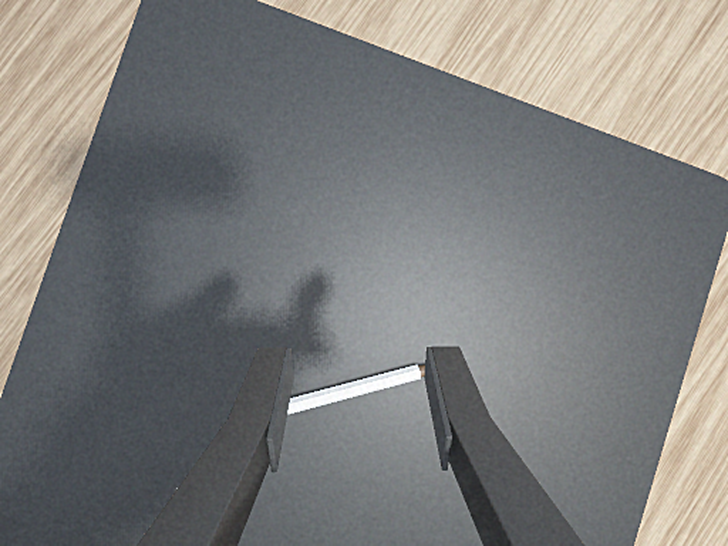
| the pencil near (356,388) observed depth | 27 cm. |
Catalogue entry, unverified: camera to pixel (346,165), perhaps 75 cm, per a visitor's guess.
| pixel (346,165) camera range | 27 cm. |
